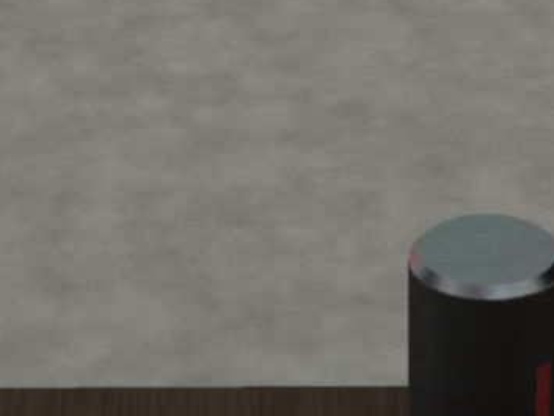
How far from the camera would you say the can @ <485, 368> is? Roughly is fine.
1.3 m

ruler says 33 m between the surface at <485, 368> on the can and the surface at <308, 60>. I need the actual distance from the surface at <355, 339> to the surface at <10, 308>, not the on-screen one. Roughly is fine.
0.3 m

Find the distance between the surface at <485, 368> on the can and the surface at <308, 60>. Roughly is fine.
About 2.2 m, going by the photo. Is 33 m a typo?

